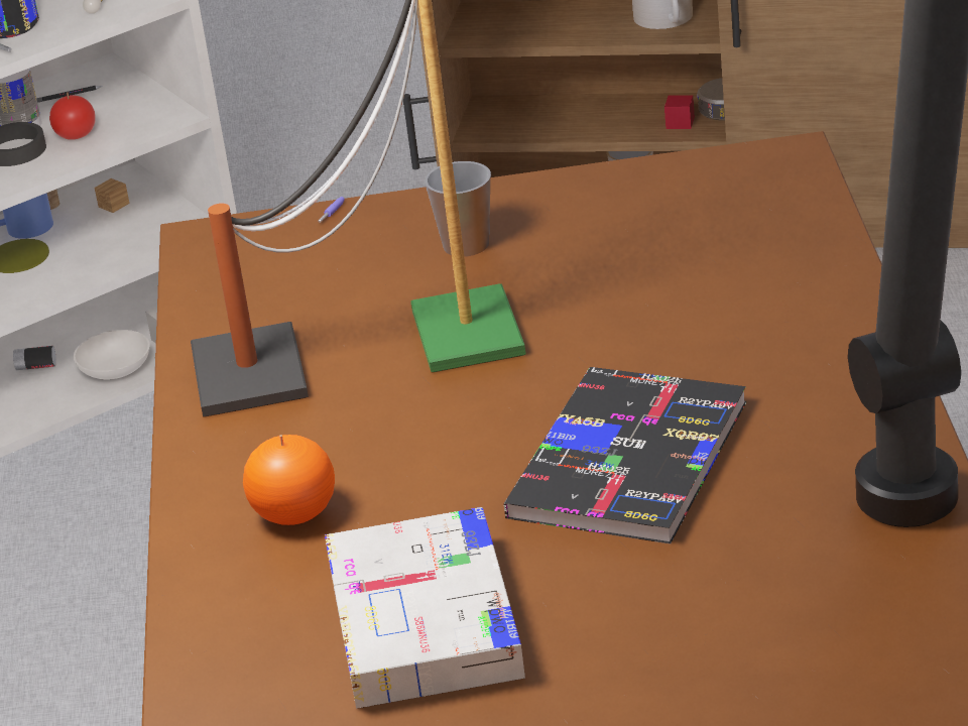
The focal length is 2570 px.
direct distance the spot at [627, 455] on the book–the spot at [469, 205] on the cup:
1.4 feet
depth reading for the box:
6.9 feet
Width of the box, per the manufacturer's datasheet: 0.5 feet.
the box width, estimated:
0.5 feet
